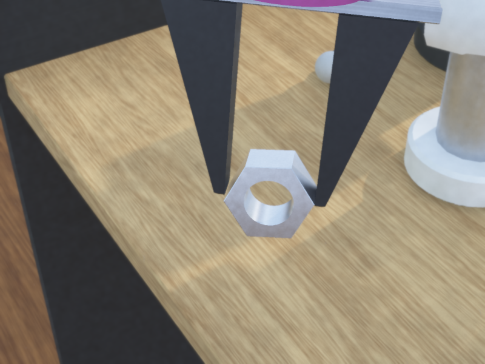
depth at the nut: 33.9 centimetres
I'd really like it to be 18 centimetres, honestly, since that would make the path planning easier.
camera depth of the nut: 33.9 centimetres
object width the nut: 3.6 centimetres
